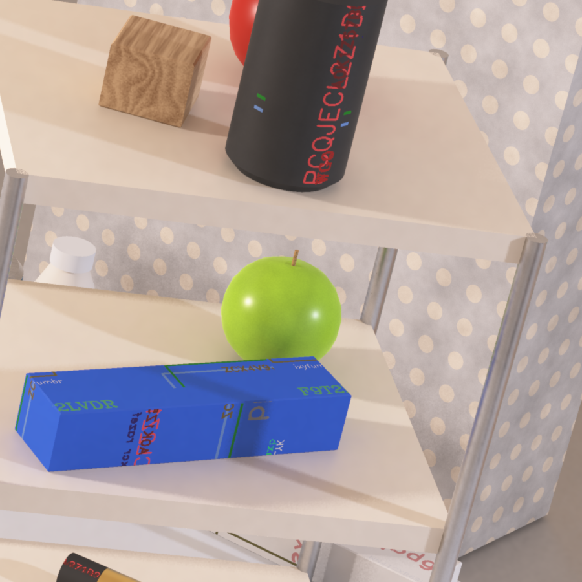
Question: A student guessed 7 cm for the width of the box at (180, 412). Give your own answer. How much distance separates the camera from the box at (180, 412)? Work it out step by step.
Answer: Actual span ≈ 5.8 cm
Edges: (180, 364), (186, 461)
Span in pixels = √((186 - 180)² + (461 - 364)²) = 97 px
Focal length ≈ 3170 px
Depth = focal length · actual span / span in pixels = 3170 · 5.8 / 97 = 189.5 cm
